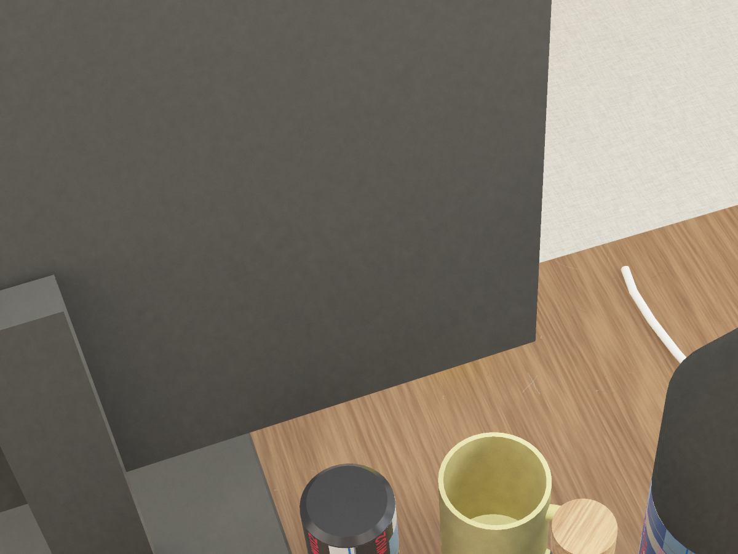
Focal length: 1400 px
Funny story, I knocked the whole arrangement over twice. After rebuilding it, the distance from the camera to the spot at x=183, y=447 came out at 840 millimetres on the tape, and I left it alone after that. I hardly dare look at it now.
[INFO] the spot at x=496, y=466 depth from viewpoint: 862 millimetres
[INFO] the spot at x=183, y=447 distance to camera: 840 millimetres
